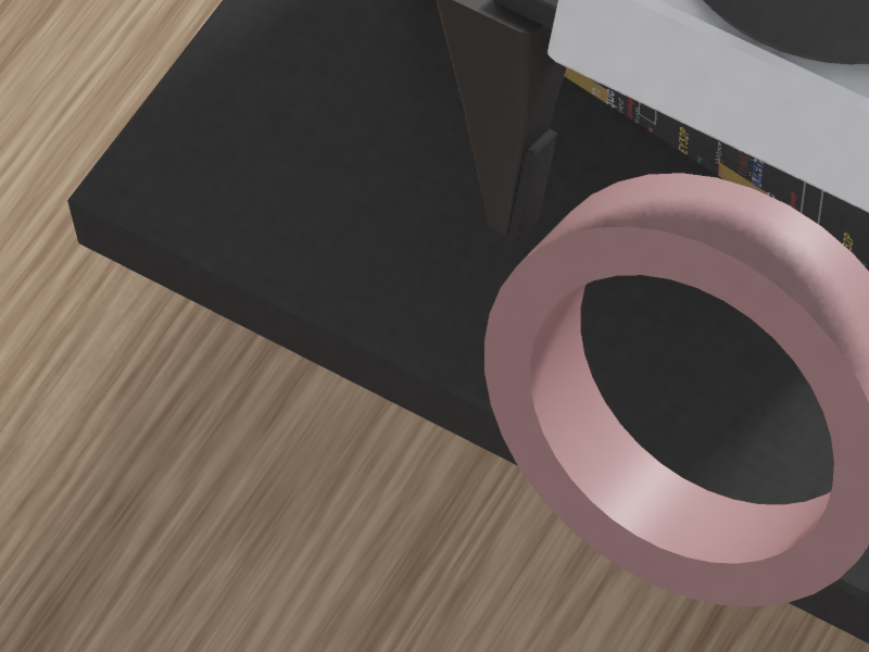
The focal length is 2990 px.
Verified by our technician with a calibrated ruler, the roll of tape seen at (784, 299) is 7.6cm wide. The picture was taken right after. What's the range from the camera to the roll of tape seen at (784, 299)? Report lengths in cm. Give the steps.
True size ≈ 7.6 cm (as stated)
Edge pixels: (551, 231), (867, 547)
Apparent size = √((867 − 551)² + (547 − 231)²) = 447 px
Depth = focal length × true size ÷ apparent size = 2990 × 7.6 ÷ 447 = 50.8 cm
